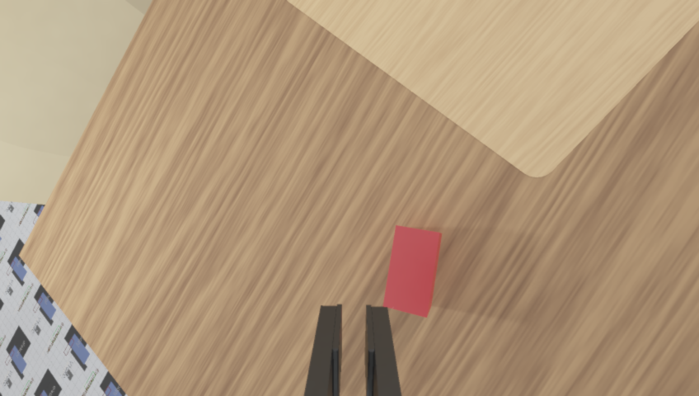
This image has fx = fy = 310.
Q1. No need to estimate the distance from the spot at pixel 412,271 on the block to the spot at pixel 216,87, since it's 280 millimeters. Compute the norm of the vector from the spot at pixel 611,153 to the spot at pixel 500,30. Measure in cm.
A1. It comes to 12.2 centimeters.

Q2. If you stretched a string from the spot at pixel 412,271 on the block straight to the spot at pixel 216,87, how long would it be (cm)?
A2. That's given as 28 centimeters.

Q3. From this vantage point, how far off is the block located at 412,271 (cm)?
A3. The camera is 20.7 centimeters from the block located at 412,271.

